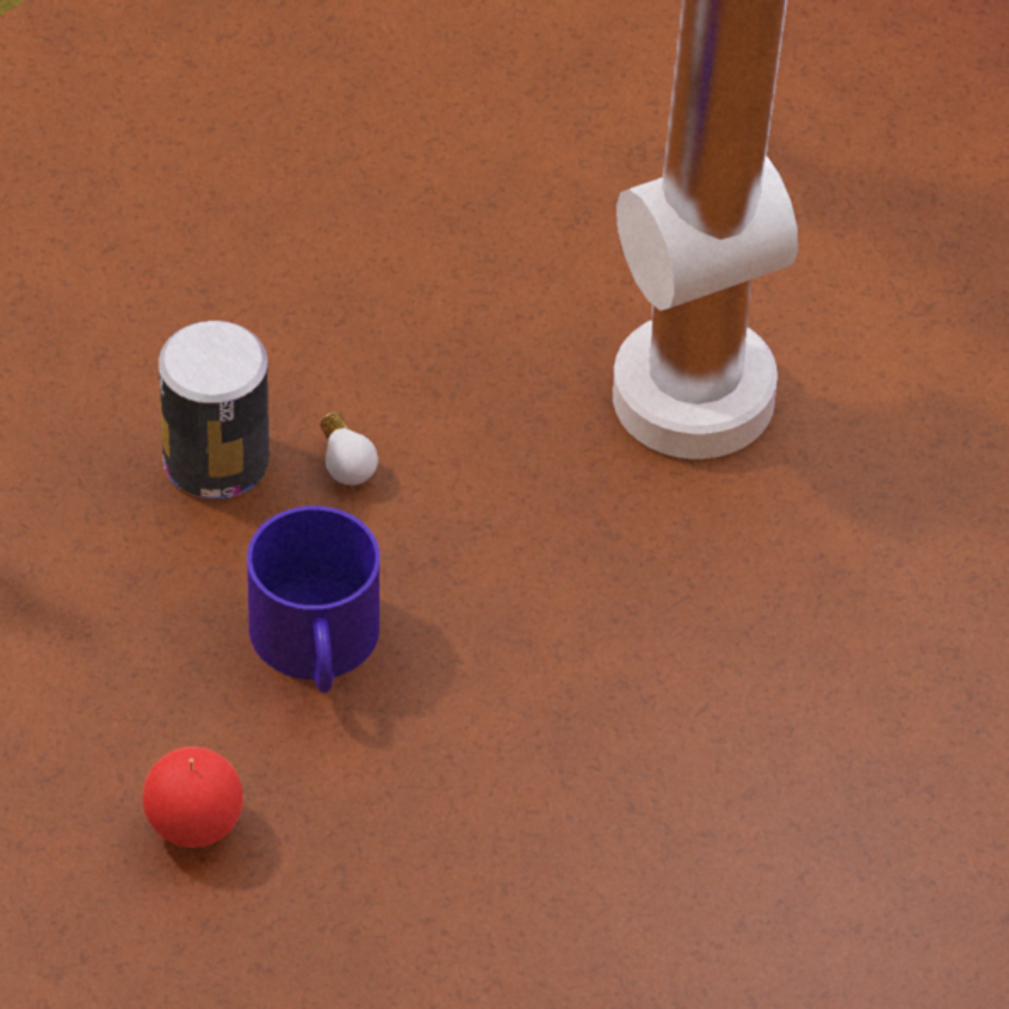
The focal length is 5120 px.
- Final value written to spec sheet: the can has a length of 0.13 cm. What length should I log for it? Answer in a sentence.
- It looks closer to 0.13m, so I'd double-check that 0.13 cm.
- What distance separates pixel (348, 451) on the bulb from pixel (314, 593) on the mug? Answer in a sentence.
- They're about 0.11m apart.
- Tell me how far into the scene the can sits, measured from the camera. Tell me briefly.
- About 3.47m from the camera.
